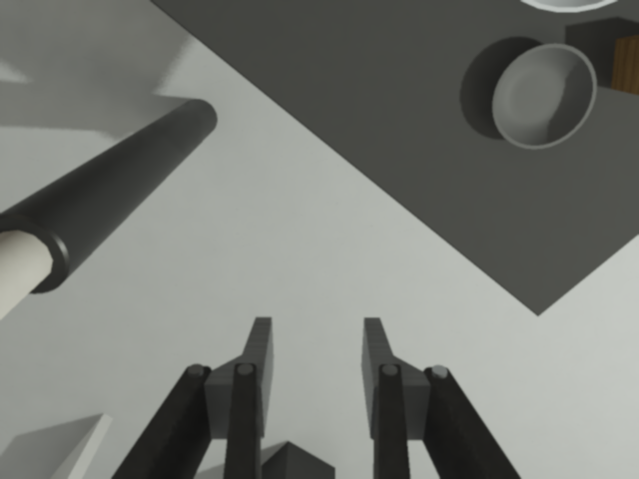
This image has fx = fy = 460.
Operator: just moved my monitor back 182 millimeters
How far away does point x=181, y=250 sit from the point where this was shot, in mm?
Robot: 1281
